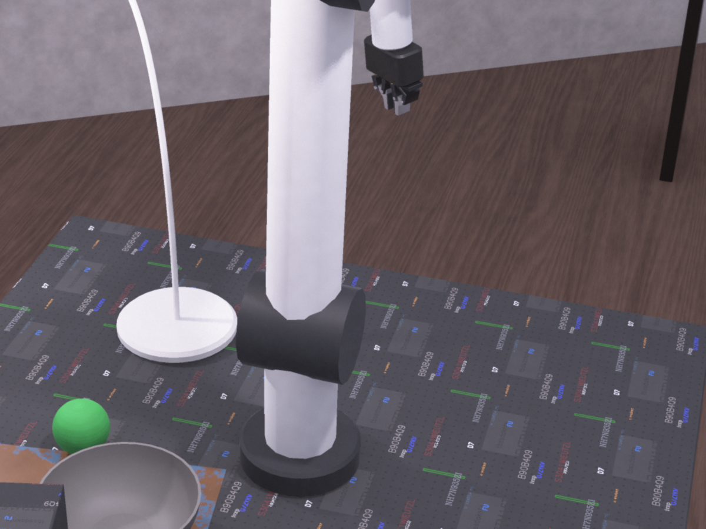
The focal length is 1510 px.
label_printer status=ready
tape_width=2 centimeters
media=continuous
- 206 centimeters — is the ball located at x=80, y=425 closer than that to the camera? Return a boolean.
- True
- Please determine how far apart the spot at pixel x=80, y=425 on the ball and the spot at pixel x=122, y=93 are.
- 263 centimeters
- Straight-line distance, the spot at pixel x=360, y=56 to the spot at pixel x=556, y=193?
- 81 centimeters
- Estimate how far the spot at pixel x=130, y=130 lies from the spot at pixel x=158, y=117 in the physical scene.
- 239 centimeters
